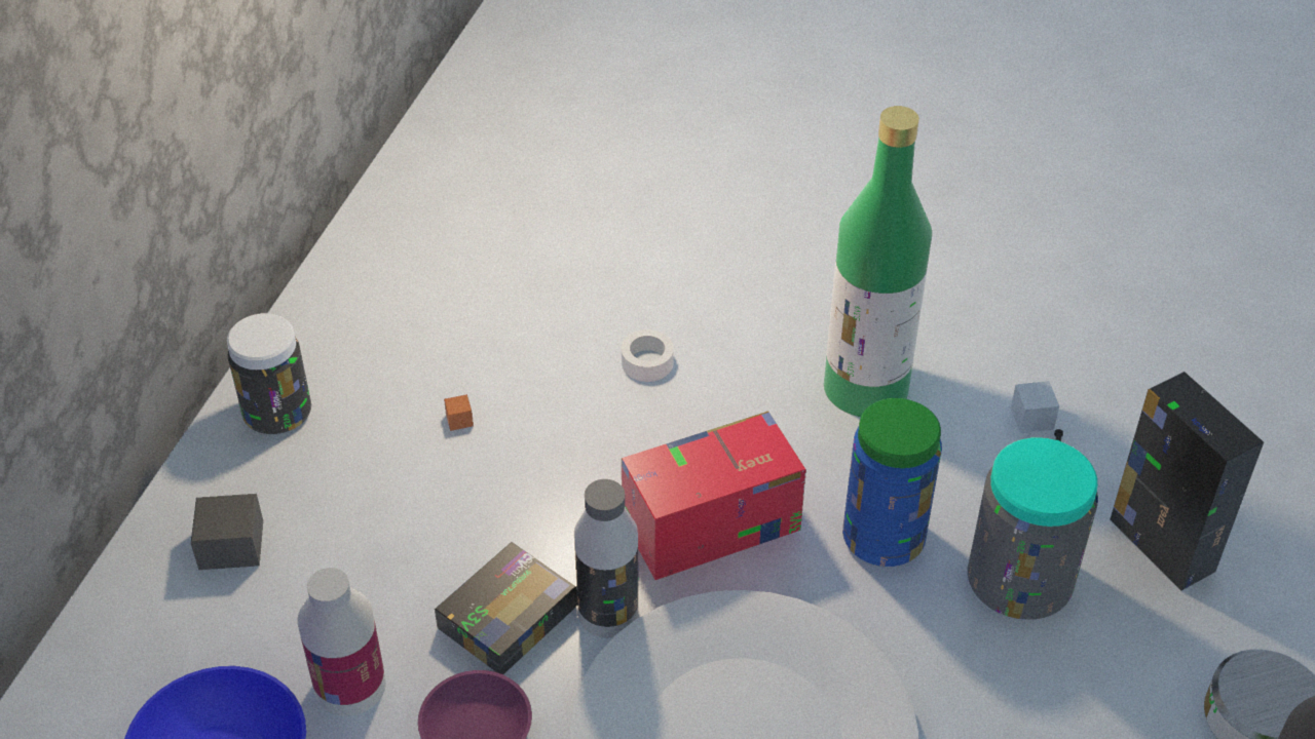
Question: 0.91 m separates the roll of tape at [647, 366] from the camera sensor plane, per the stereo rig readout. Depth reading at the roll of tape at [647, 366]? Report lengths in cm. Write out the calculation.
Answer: Depth ≈ 91.0 cm (given)
No estimate is needed, so the answer is 91.0 cm.
